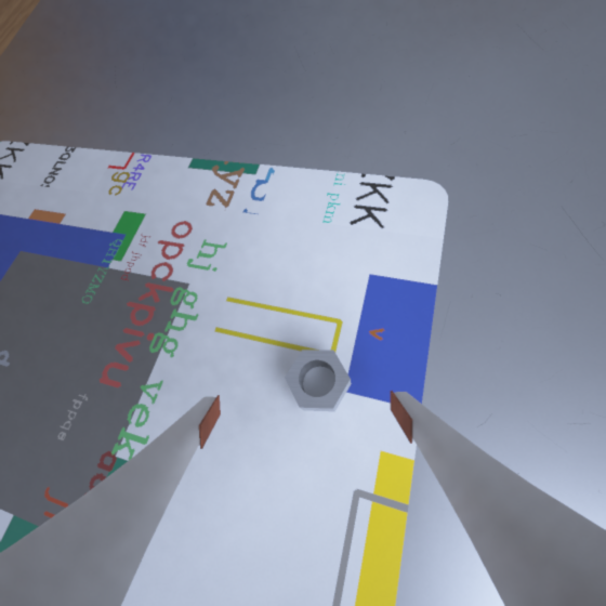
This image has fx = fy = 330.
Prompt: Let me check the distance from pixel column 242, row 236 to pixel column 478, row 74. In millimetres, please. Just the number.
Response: 199

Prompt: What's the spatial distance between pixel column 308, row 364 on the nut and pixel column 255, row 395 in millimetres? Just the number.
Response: 32

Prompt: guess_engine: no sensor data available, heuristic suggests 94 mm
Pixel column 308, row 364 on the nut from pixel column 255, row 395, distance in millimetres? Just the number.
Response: 32

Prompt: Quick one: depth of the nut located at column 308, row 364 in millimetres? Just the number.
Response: 154

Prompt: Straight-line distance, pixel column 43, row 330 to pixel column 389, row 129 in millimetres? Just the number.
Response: 250

